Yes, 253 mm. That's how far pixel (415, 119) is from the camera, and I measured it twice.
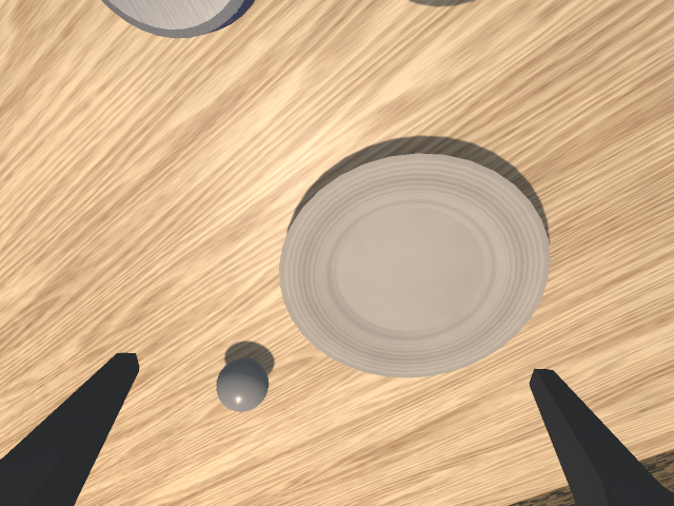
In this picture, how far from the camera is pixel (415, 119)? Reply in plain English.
It's 253 mm, as stated.
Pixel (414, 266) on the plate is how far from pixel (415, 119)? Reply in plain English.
97 mm
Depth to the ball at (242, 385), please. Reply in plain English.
The depth is 323 mm.
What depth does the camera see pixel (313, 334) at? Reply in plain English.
That's 321 mm.
